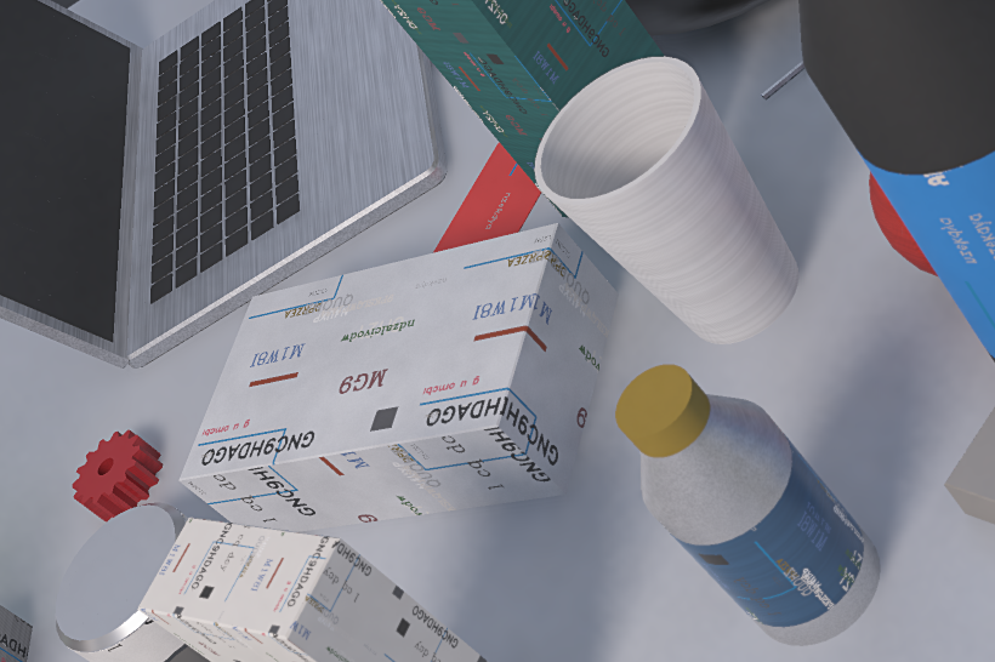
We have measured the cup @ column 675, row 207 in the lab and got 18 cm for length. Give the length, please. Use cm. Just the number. 18
